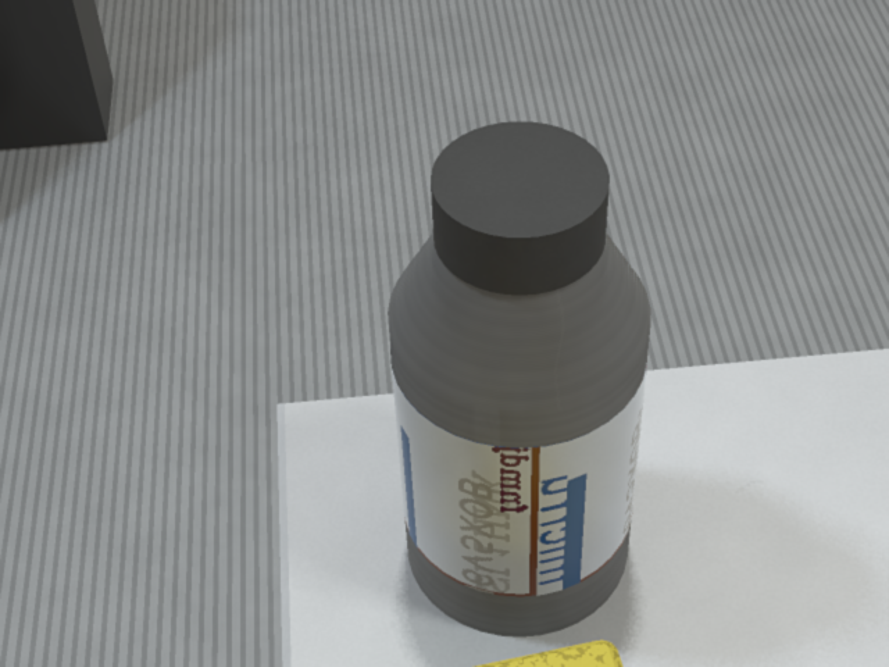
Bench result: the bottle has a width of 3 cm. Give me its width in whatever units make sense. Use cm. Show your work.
True size ≈ 3.0 cm, as given
So the width is 3.0 cm.
